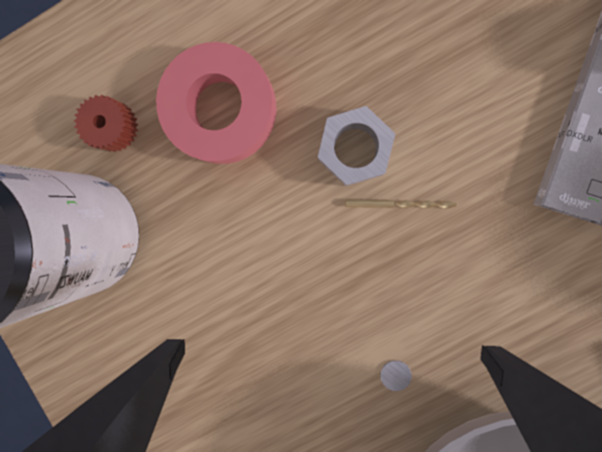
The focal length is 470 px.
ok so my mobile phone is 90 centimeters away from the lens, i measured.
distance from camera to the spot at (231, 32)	28.1 centimeters
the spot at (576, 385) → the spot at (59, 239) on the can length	29 centimeters
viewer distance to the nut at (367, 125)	25.8 centimeters
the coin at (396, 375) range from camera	28.1 centimeters
